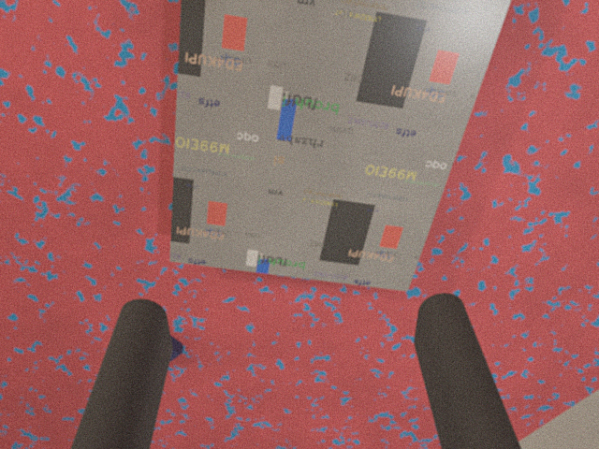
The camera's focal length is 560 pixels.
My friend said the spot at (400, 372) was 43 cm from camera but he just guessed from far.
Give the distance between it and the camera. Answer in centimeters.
48.9 cm
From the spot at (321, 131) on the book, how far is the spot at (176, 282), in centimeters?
17.9 cm
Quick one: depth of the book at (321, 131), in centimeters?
32.9 cm
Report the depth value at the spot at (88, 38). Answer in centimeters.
32.8 cm
